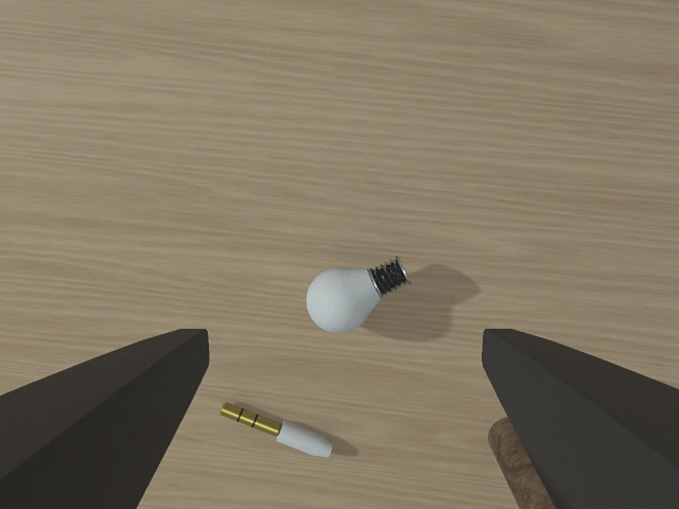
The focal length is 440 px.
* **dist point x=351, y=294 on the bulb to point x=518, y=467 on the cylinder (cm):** 10
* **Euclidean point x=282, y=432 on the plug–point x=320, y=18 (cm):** 18
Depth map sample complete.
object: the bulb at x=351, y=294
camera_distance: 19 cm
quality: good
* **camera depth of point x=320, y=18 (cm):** 19
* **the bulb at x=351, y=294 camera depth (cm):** 19
